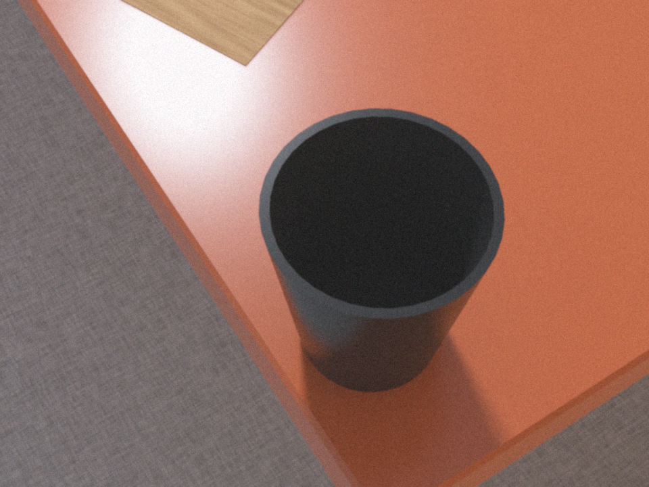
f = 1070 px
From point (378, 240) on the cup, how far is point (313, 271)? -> 25 mm
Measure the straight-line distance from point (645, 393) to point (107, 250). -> 575 mm
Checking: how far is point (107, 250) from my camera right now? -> 1145 mm
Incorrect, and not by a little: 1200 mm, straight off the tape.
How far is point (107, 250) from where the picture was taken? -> 1200 mm
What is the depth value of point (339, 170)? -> 347 mm
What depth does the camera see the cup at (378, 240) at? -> 380 mm
